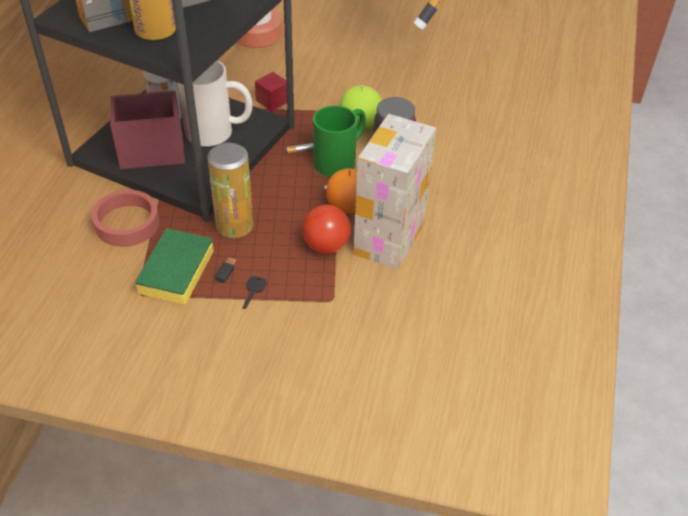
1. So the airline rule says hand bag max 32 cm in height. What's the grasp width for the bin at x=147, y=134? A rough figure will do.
10 cm
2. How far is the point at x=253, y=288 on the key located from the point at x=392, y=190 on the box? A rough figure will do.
23 cm
